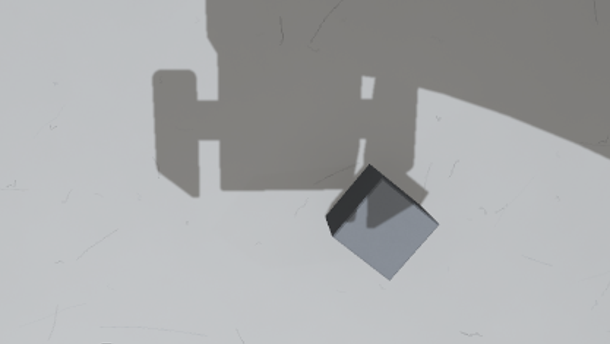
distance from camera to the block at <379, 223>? It's about 223 millimeters away.
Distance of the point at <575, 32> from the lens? It's about 243 millimeters away.
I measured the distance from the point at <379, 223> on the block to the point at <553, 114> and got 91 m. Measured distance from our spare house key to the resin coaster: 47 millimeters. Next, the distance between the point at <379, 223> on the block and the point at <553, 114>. 91 m can't be right. It looks like about 91 millimeters.
